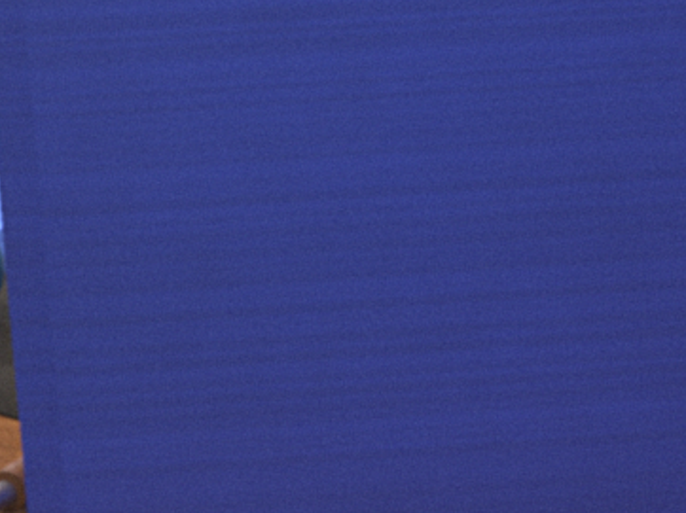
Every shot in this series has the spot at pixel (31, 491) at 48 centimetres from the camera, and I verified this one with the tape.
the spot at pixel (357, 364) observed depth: 47 centimetres
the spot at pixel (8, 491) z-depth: 68 centimetres
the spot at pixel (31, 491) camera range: 48 centimetres
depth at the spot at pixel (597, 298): 47 centimetres
